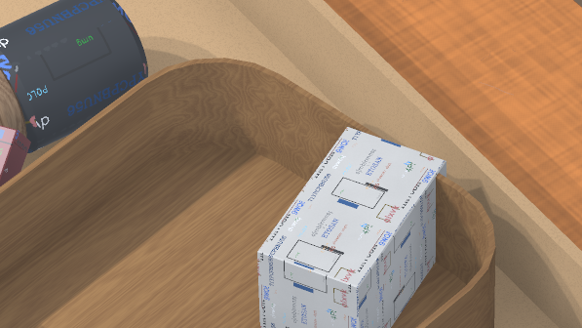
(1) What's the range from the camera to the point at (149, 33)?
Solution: 2.94 m, roughly.
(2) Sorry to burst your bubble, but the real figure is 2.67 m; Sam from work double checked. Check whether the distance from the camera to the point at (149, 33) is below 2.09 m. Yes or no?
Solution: no
